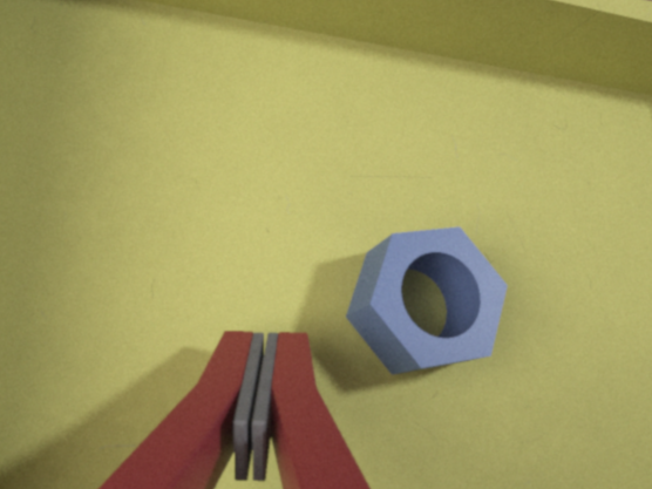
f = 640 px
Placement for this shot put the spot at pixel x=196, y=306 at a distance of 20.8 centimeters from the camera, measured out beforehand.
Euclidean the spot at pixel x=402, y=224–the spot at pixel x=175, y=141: 8.8 centimeters
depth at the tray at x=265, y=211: 22.5 centimeters
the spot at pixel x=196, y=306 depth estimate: 20.8 centimeters
